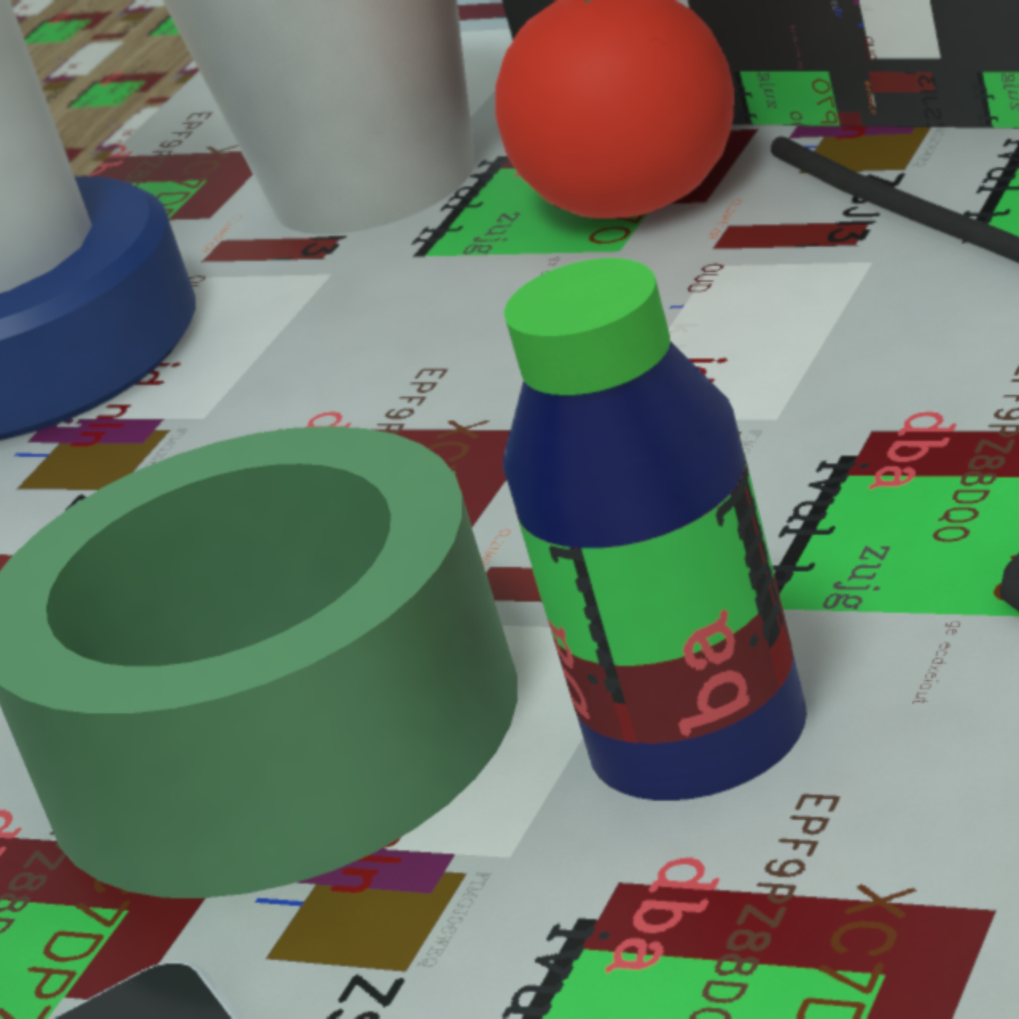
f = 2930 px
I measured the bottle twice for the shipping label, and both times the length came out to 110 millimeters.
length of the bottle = 110 millimeters
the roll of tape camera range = 572 millimeters
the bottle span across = 45 millimeters
